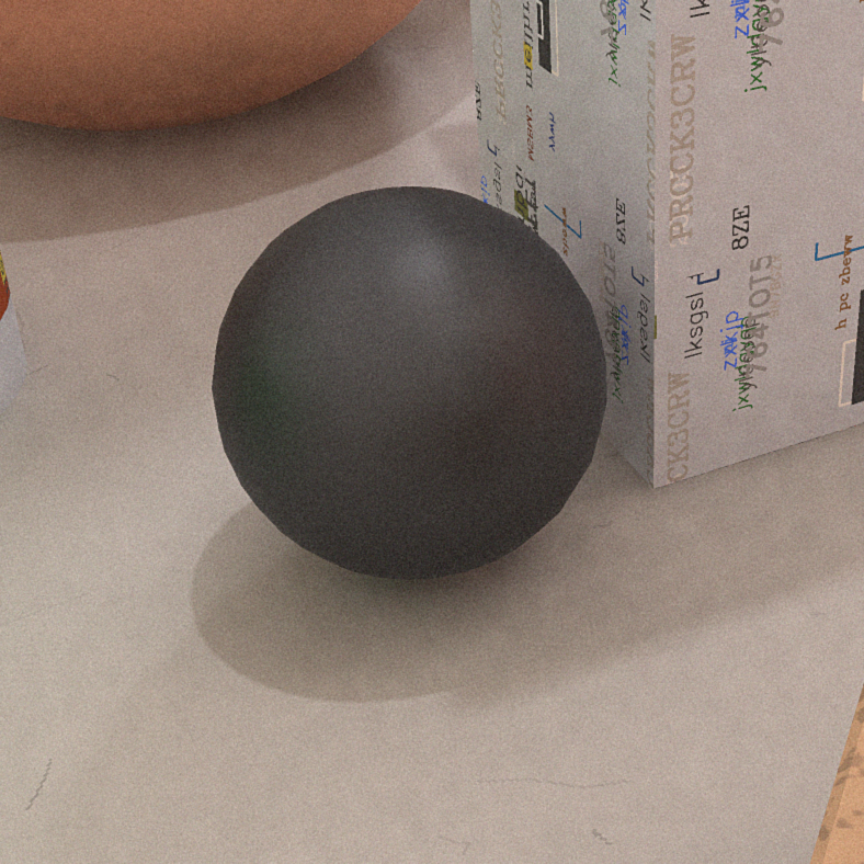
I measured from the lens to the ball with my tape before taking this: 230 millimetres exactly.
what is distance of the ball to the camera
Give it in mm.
230
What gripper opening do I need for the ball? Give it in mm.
59
